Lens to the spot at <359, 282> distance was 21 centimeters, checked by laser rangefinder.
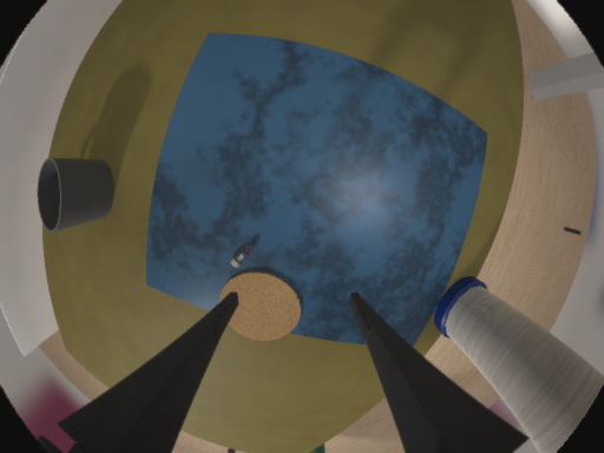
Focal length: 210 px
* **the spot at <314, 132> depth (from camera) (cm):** 18
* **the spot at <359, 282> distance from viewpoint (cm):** 21
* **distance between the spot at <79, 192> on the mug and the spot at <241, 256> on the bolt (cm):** 19.1
